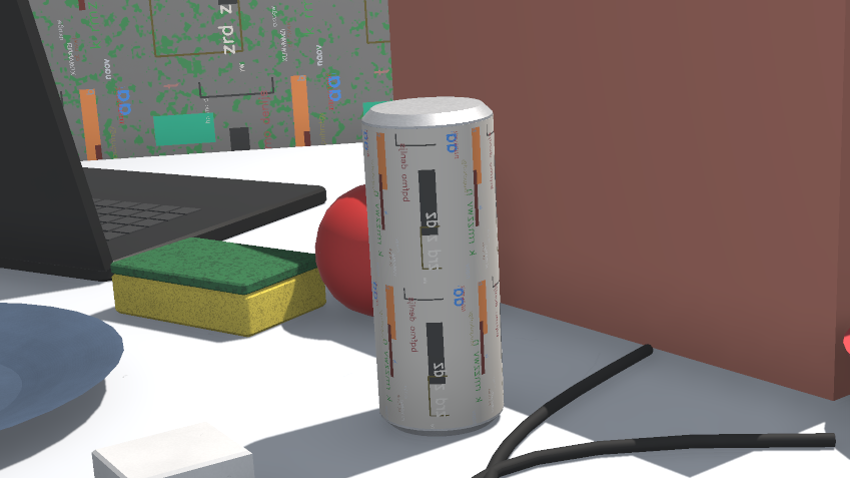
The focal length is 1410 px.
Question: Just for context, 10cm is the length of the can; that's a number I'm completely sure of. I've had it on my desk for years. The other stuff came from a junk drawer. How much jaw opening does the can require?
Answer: around 3.7cm

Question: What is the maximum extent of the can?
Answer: 10cm

